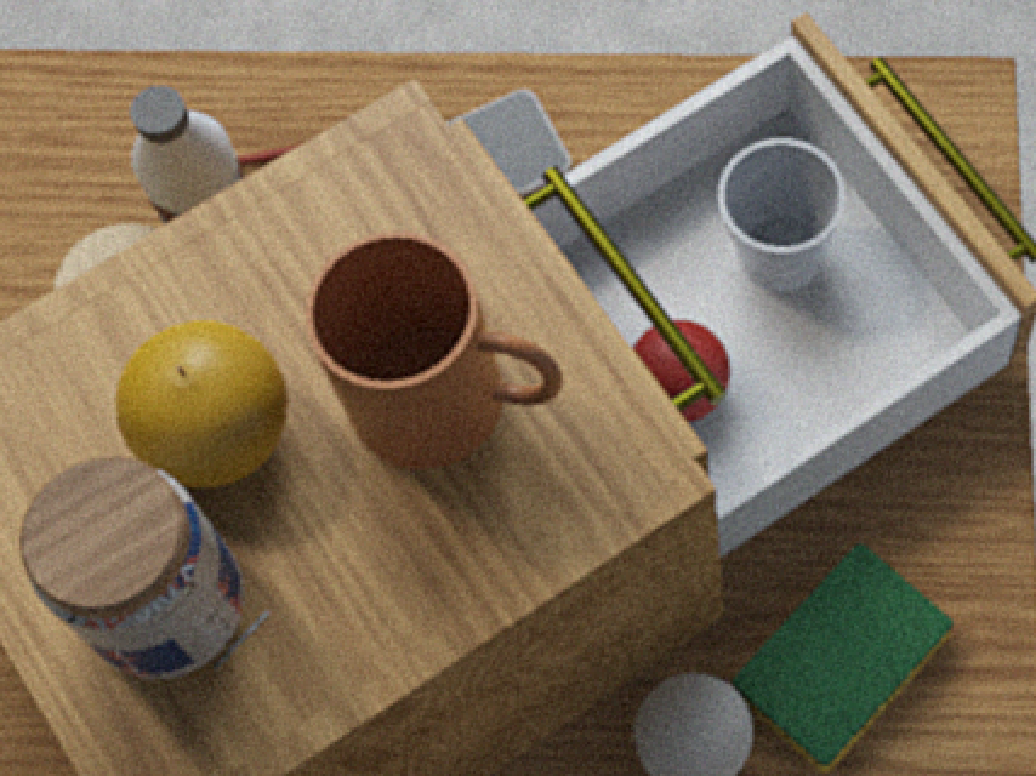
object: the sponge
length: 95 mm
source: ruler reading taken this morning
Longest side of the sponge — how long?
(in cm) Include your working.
True size = 9.5 cm (from the question)
Answer: 9.5 cm
